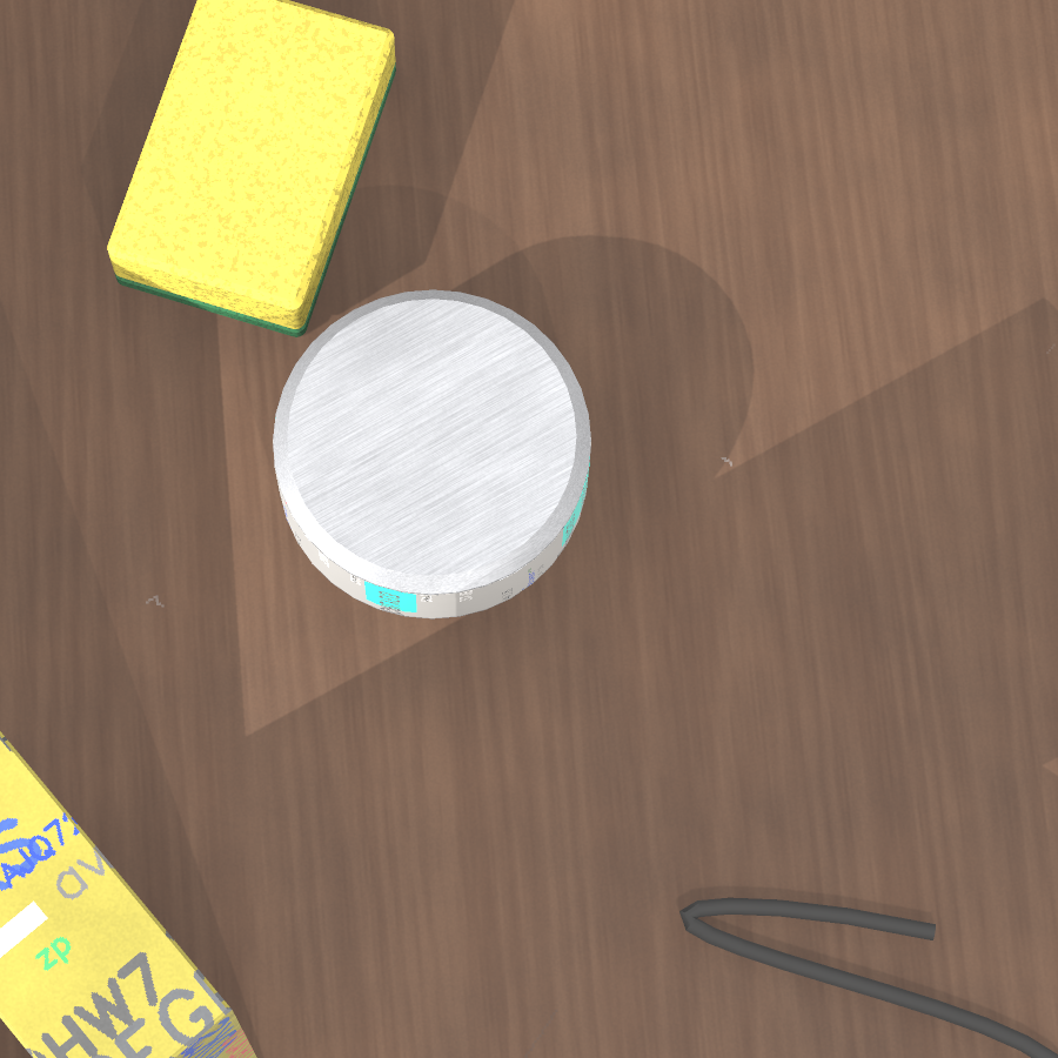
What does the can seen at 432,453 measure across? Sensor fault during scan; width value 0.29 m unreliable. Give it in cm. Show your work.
Distance ≈ 91.1 cm
Endpoints: (274, 454), (589, 454)
Apparent size = 589 - 274 = 315 px
Focal length ≈ 3420 px
True size = distance * apparent size / focal length = 91.1 * 315 / 3420 = 8.4 cm
